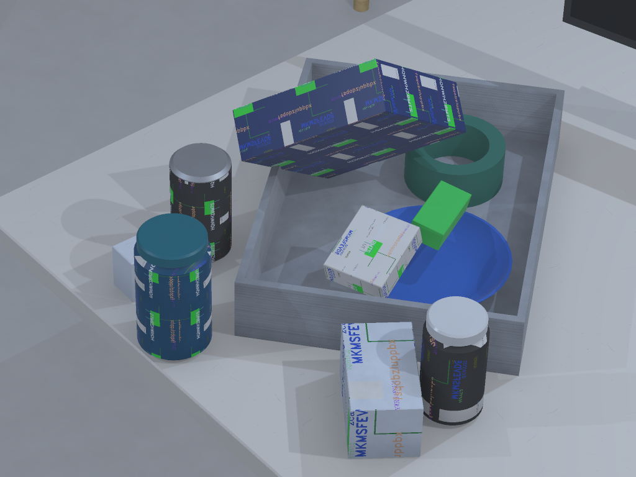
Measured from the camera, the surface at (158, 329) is 8 ft away.
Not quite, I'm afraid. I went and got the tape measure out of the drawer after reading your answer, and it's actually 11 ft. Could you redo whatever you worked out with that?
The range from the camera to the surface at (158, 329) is 11 ft.
